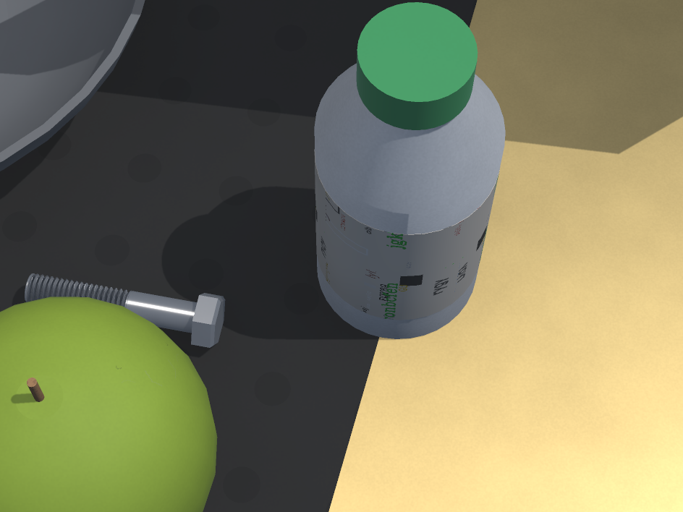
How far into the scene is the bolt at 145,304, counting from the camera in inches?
17.2 inches

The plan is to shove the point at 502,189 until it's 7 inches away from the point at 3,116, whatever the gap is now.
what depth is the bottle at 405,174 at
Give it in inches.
14.4 inches

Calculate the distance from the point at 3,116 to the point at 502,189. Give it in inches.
6.7 inches

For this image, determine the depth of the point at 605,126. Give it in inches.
19 inches

